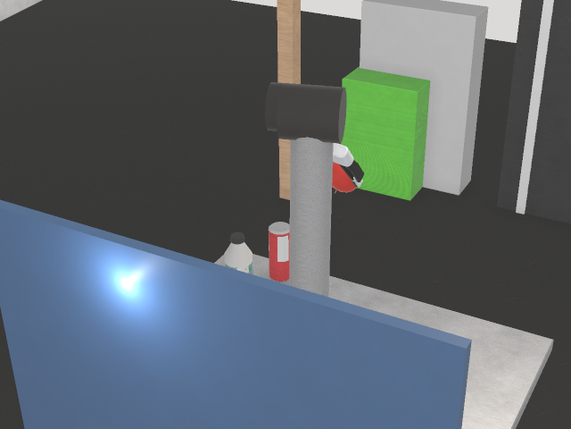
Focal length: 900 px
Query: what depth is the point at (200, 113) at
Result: The point at (200, 113) sits about 5.1 m away.
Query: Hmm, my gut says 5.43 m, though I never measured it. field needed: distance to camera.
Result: 5.1 m, roughly.
